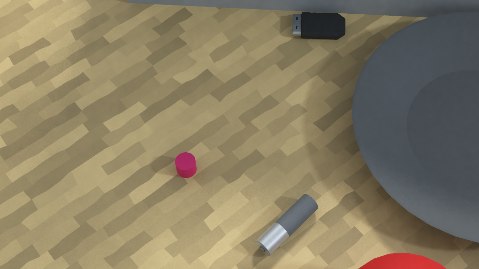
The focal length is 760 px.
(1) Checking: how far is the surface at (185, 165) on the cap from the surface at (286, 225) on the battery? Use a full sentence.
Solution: The 3D distance between the surface at (185, 165) on the cap and the surface at (286, 225) on the battery comes to 8.6 centimeters.
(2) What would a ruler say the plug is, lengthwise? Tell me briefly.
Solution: Along its longest axis, the plug measures 4.3 centimeters.
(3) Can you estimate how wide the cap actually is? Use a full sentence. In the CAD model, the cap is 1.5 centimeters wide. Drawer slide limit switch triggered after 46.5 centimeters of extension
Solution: The physical width of the cap comes out to 1.5 centimeters.
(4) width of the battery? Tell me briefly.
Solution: In reality, the battery is 1.4 centimeters wide.
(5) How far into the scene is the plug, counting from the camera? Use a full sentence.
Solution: The range from the camera to the plug is 63.2 centimeters.
